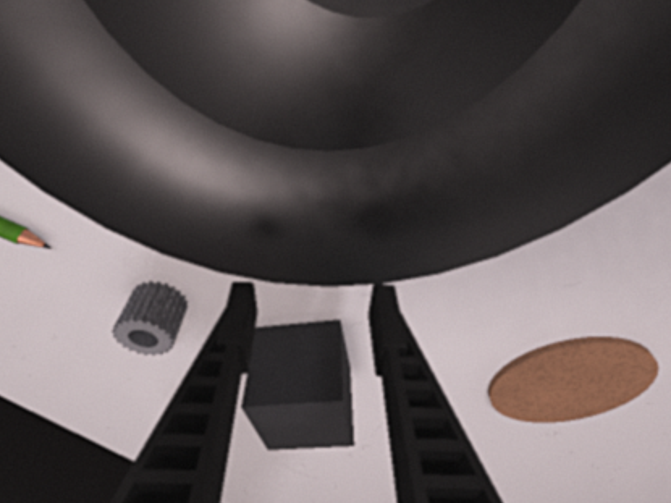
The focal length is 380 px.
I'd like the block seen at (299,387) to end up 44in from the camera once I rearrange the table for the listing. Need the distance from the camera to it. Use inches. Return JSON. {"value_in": 6.5}
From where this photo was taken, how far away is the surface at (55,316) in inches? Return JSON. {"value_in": 7.4}
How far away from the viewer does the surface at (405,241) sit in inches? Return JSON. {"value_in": 5.6}
